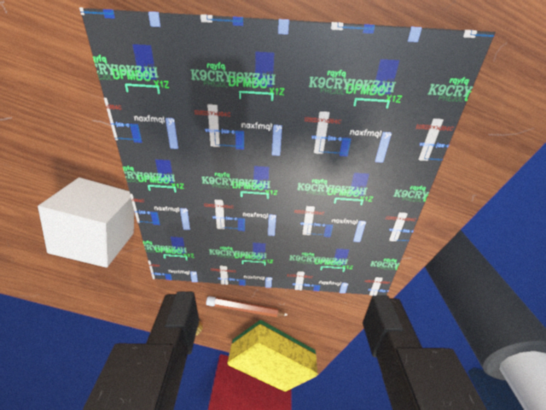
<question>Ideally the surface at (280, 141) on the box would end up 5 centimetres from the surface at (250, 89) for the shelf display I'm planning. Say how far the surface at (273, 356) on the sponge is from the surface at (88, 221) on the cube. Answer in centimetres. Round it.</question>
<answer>26 centimetres</answer>
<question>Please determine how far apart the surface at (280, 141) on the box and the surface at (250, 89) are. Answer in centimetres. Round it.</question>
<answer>4 centimetres</answer>
